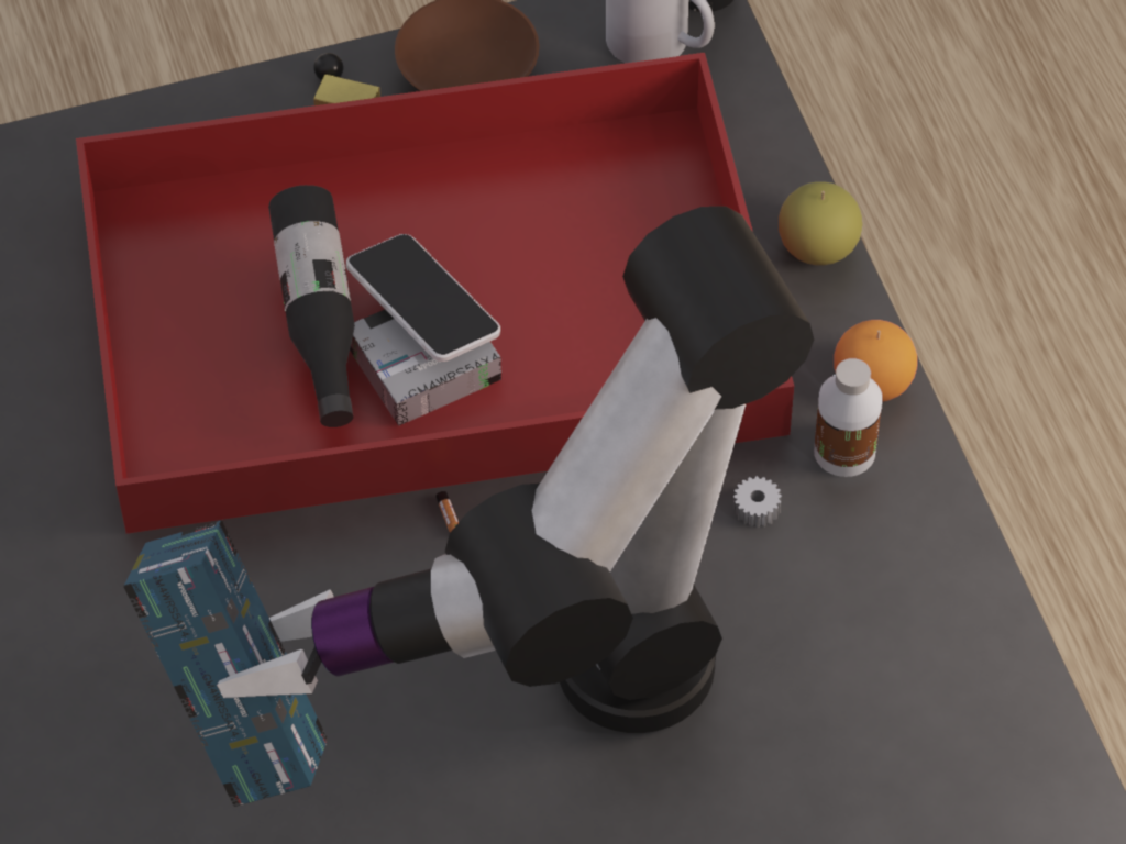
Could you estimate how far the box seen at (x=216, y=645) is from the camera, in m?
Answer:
2.45 meters
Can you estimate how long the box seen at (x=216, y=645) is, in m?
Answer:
0.22 meters
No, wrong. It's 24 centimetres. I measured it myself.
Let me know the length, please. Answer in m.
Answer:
0.24 meters
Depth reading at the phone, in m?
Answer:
3.22 meters
